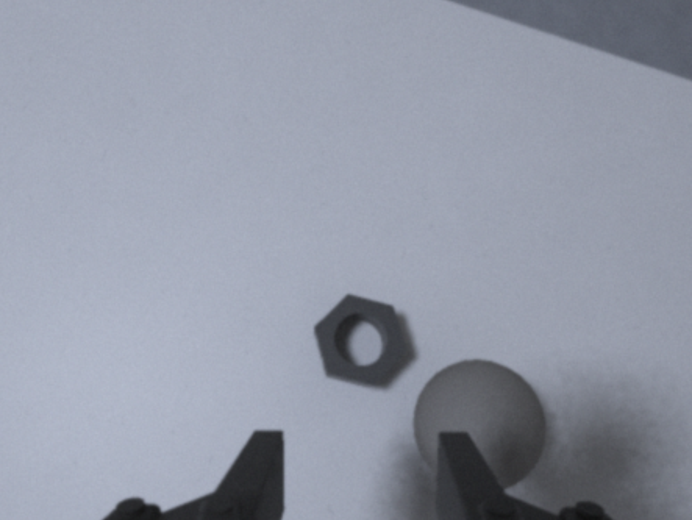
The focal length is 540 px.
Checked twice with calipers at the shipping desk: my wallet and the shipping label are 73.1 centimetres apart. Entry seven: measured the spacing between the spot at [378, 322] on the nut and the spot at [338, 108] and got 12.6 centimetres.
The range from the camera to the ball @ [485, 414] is 20.9 centimetres.
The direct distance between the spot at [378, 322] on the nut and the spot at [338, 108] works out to 12.6 centimetres.
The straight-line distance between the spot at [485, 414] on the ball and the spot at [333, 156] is 15.9 centimetres.
